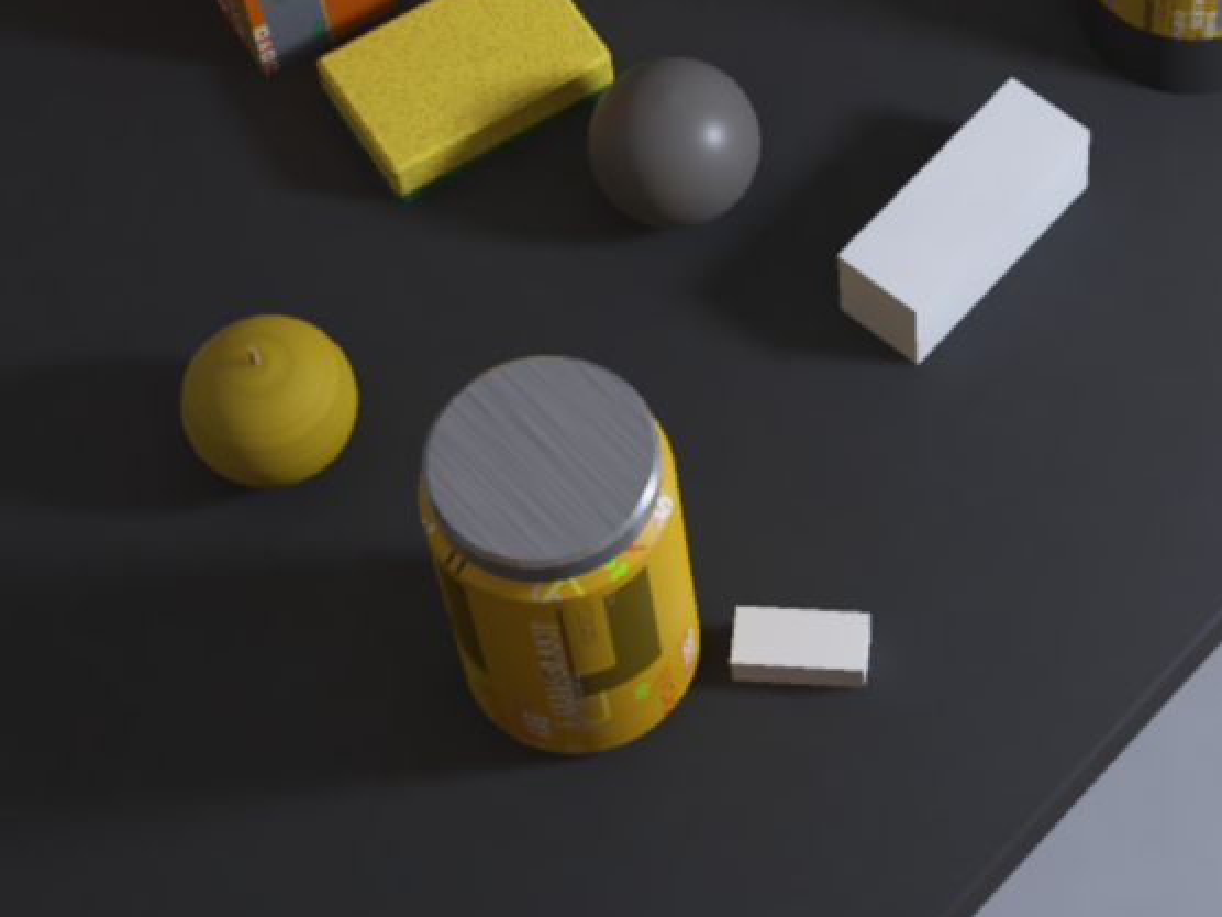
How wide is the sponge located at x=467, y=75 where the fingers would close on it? 6.6 centimetres
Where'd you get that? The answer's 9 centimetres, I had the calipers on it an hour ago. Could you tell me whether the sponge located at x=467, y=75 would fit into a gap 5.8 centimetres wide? Nope
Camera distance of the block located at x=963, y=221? 186.5 centimetres
